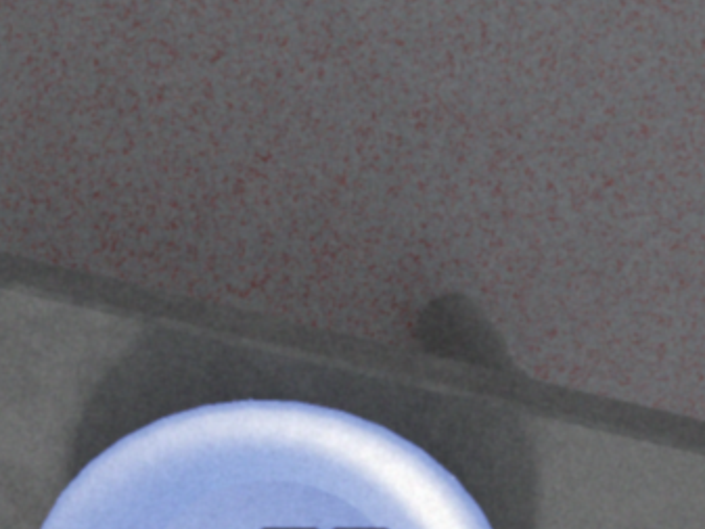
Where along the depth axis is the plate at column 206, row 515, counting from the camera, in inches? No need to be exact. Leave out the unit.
10
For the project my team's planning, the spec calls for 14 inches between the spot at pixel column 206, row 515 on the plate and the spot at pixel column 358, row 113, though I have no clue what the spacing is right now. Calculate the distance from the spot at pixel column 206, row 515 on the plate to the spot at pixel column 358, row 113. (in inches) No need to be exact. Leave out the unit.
27
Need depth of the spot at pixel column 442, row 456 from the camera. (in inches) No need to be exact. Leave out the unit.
10
